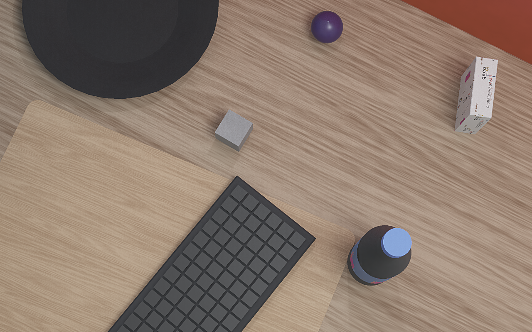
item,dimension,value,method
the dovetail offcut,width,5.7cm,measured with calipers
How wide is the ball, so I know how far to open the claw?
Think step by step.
Depth ≈ 126.3 cm
Edges: (311, 27), (343, 27)
Span in the image = 343 - 311 = 32 px
Focal length ≈ 970 px
Actual span = depth * span in the image / focal length = 126.3 * 32 / 970 = 4.2 cm
